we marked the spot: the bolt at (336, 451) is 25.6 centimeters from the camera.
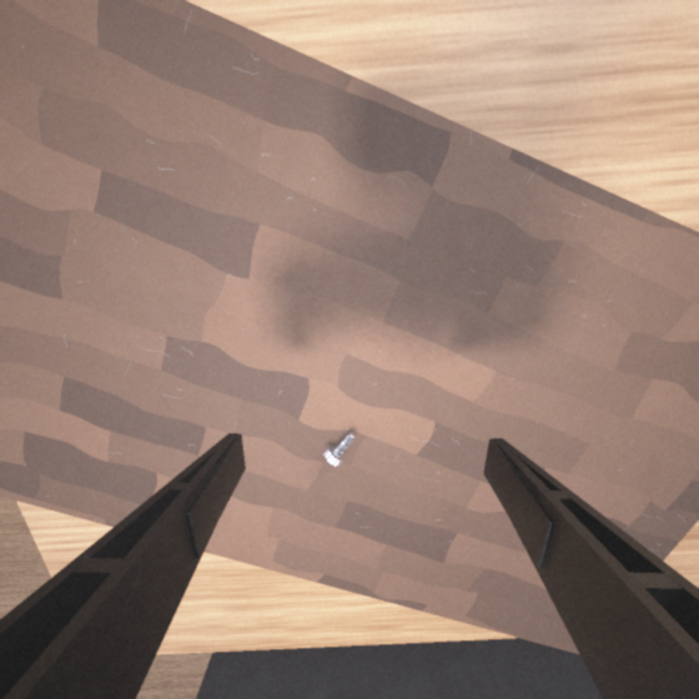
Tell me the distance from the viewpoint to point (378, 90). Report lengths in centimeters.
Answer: The camera is 19.4 centimeters from point (378, 90).
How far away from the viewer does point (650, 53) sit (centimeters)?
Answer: 18.9 centimeters.
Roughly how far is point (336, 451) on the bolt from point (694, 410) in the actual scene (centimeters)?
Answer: 31.6 centimeters
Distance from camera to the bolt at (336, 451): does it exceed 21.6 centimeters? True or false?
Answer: true
